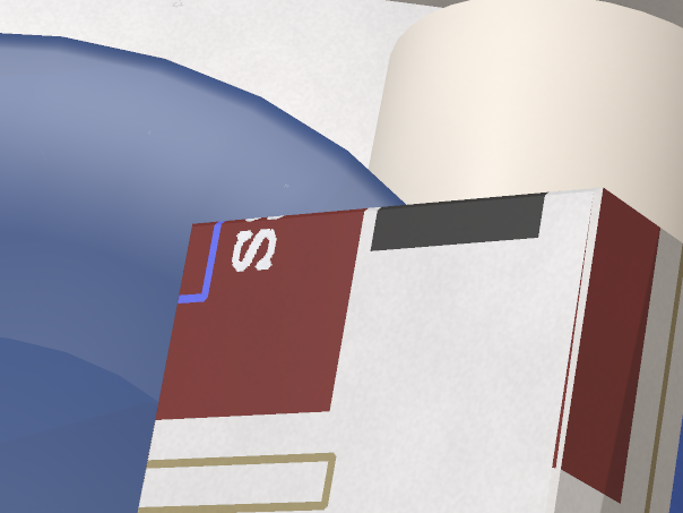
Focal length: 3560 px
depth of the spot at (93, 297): 53.8 cm
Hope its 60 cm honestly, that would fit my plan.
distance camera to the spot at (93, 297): 53.8 cm
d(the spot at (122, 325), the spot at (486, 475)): 10.3 cm
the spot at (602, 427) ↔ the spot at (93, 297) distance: 11.3 cm
